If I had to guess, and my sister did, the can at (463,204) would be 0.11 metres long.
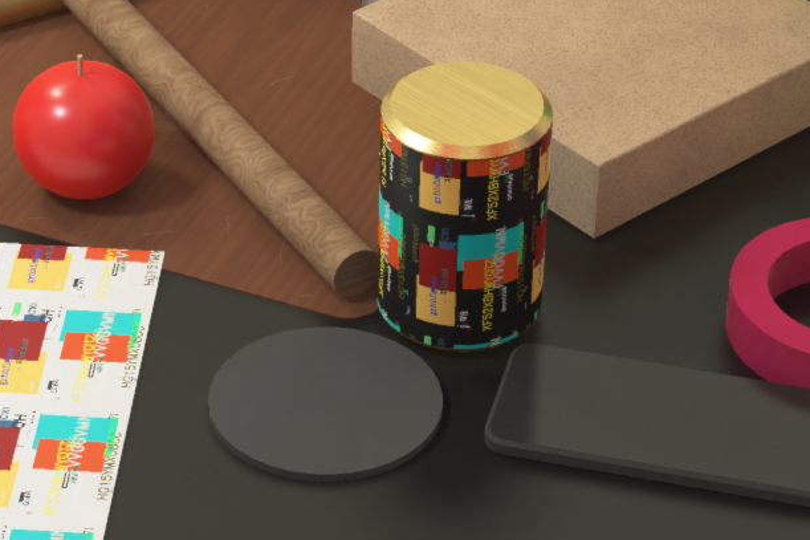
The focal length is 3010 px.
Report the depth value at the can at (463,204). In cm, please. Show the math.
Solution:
Real span ≈ 12.7 cm
Edges: (461, 351), (467, 62)
Span in pixels = √((467 − 461)² + (351 − 62)²) = 289 px
Depth = focal length × real span ÷ span in pixels = 3010 × 12.7 ÷ 289 = 132.3 cm
